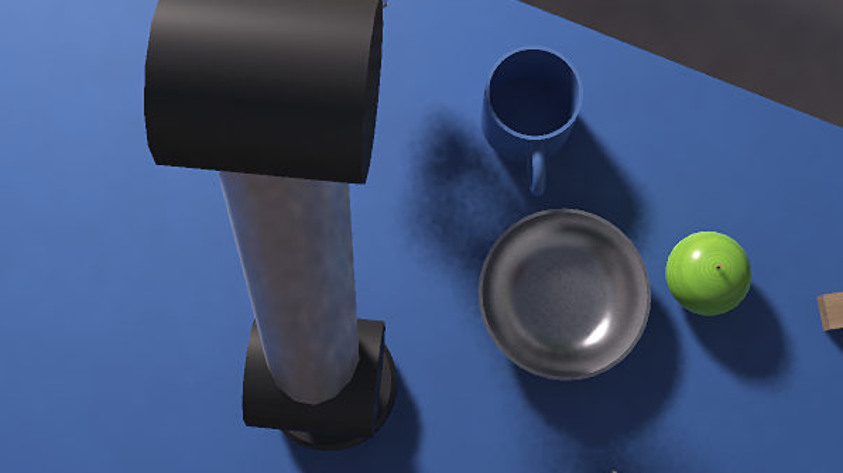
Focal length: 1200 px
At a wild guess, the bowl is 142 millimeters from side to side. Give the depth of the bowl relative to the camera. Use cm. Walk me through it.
True span: about 13.4 cm
Endpoints: (479, 295), (650, 295)
Span in the image = 650 - 479 = 171 px
Depth = focal length * true span / span in the image = 1200 * 13.4 / 171 = 94.0 cm
